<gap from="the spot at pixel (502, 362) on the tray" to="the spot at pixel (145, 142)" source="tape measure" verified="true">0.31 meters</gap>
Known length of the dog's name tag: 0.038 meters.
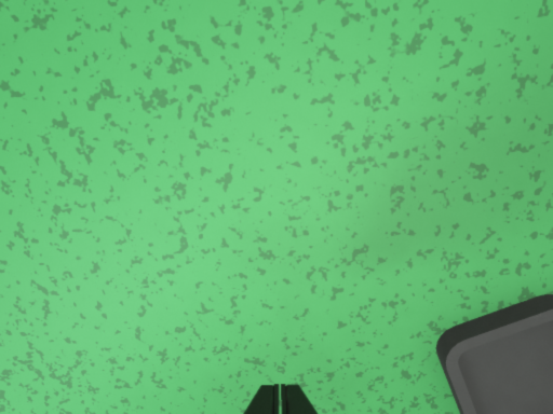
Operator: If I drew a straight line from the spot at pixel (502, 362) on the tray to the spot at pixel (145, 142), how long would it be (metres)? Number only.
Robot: 0.31
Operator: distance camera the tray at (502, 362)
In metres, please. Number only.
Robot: 0.252
